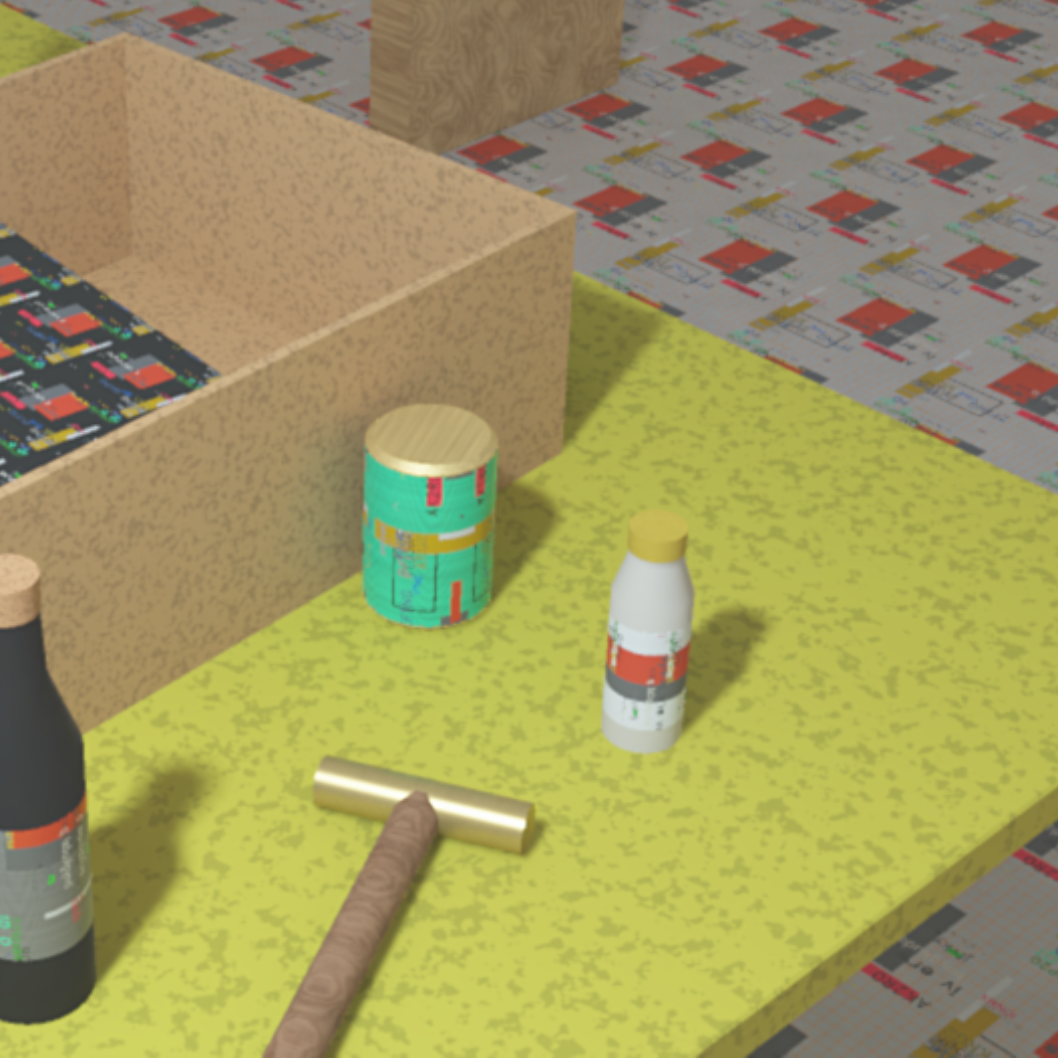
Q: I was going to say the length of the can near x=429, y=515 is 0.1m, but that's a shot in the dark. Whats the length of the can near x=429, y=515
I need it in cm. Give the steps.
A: Distance from the camera ≈ 143.1 cm
Edges: (427, 628), (432, 405)
Size in pixels = √((432 − 427)² + (628 − 405)²) = 223 px
Focal length ≈ 2550 px
True size = distance from the camera × size in pixels ÷ focal length = 143.1 × 223 ÷ 2550 = 12.5 cm
